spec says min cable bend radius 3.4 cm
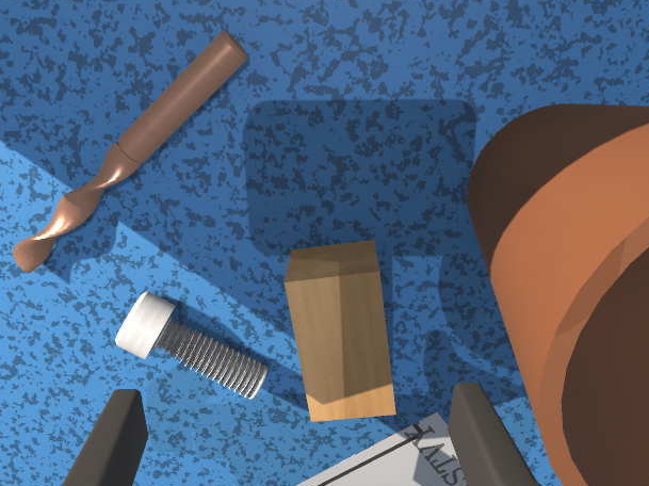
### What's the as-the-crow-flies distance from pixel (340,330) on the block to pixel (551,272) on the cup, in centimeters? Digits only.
7.7

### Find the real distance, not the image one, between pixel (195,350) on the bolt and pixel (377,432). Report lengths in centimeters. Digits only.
7.2

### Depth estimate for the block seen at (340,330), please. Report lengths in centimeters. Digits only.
14.3

